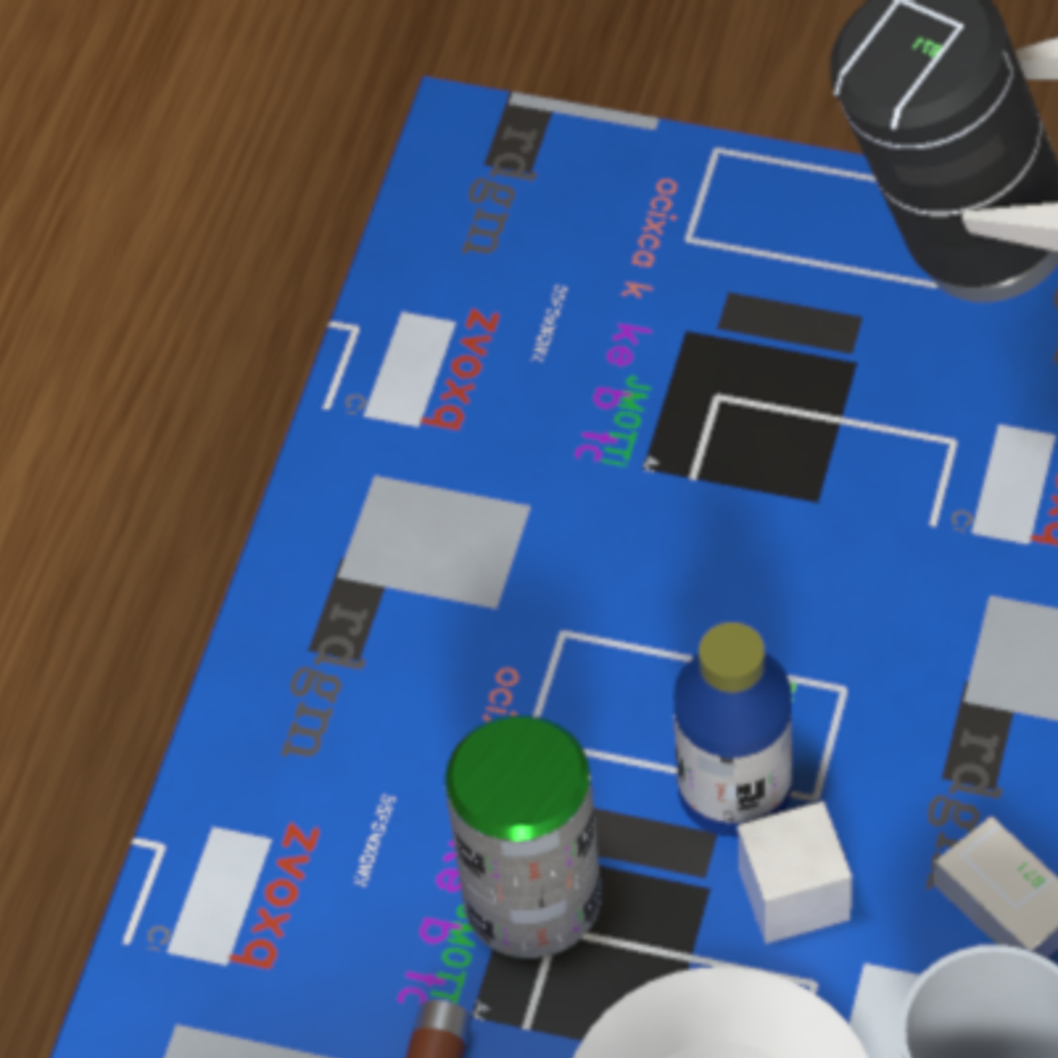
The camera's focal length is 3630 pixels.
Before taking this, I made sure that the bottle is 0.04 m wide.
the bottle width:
0.04 m
